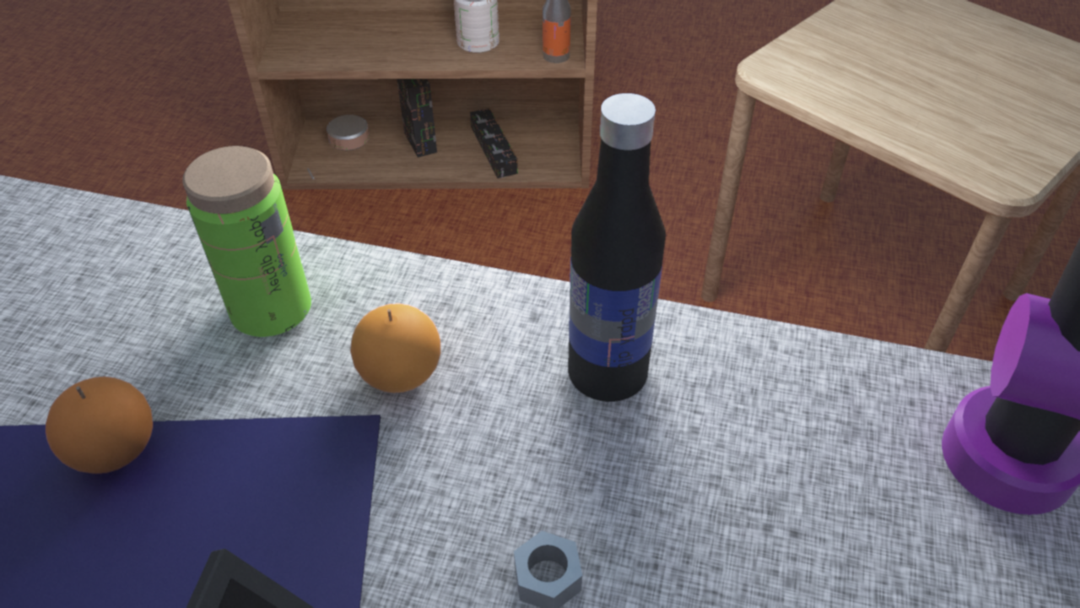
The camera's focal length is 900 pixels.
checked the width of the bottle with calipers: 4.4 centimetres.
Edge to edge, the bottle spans 4.4 centimetres.
